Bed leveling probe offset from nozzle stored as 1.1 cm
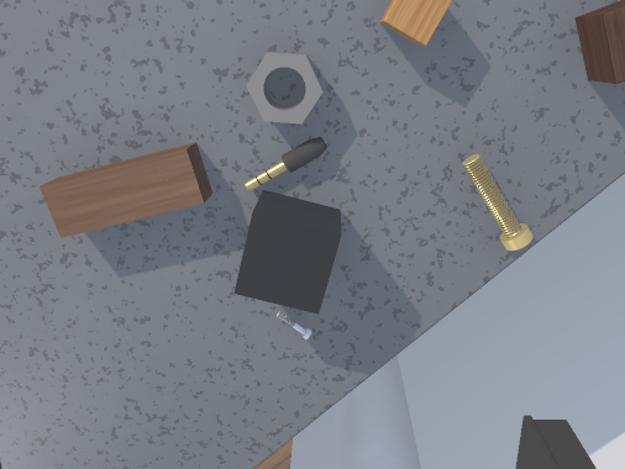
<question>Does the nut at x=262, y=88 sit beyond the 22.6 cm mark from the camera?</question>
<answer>yes</answer>
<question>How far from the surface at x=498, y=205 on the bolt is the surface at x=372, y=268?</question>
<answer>9.1 cm</answer>
